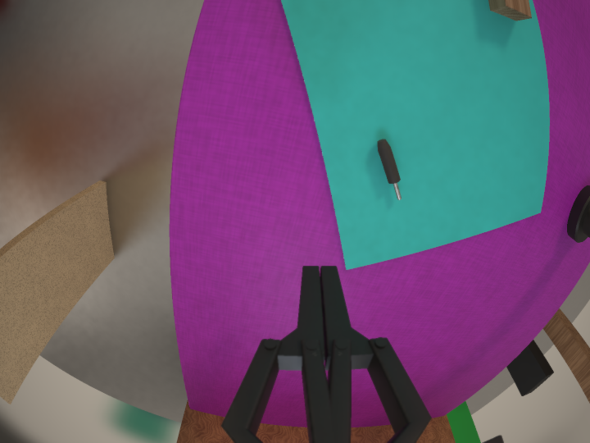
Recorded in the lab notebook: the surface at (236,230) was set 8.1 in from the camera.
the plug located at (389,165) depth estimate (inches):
6.6
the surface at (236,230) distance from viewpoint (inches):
8.1
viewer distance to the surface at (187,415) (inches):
15.5
